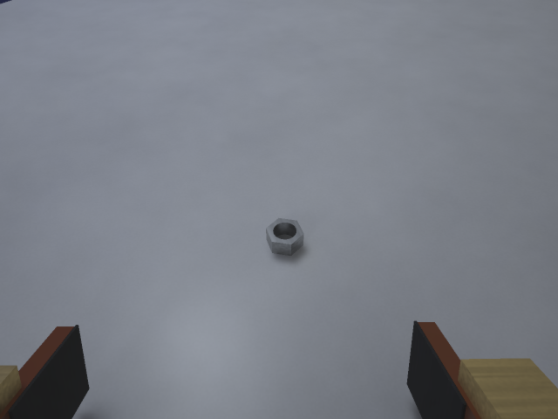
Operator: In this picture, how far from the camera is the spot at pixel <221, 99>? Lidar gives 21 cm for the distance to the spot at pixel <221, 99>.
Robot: 21 cm.
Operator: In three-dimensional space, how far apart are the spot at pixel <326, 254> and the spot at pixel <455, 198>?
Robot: 5.7 cm.
